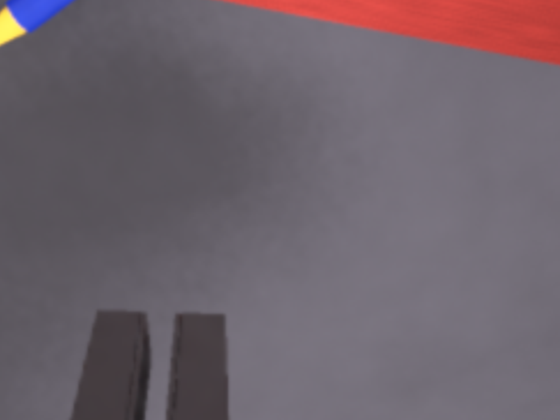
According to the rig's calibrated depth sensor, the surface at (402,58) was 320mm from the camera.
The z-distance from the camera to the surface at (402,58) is 320mm.
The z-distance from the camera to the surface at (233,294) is 384mm.
